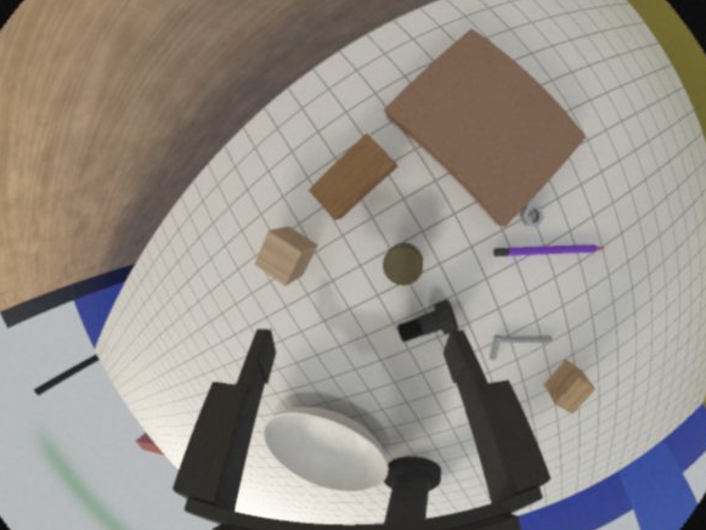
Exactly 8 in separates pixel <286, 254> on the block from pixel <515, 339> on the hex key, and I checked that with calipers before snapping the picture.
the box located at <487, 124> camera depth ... 6 in
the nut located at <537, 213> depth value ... 6 in
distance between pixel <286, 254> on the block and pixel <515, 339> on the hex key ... 8 in
